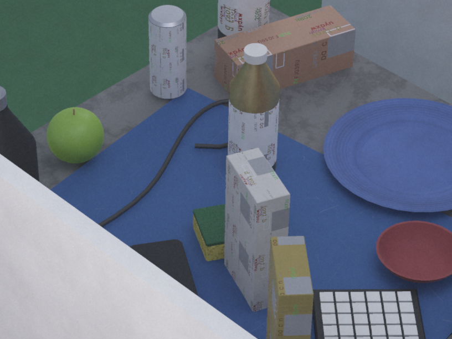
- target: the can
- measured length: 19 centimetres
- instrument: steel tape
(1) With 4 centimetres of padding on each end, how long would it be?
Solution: 27 centimetres.
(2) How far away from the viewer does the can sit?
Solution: Approximately 293 centimetres.
